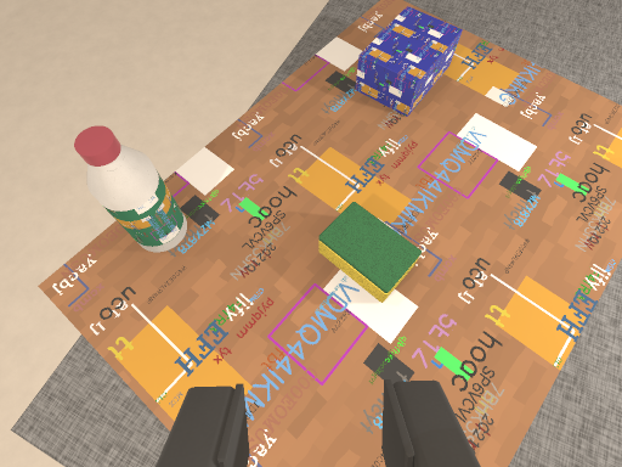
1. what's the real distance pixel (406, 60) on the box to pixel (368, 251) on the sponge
0.248 meters.
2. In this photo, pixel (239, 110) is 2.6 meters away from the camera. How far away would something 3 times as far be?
7.8 meters.
